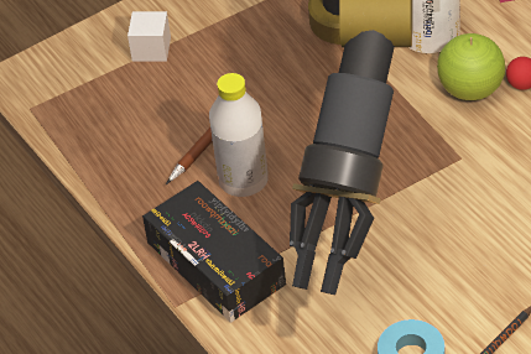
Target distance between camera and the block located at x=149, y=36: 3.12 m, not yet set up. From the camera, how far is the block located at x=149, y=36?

Around 2.28 m.

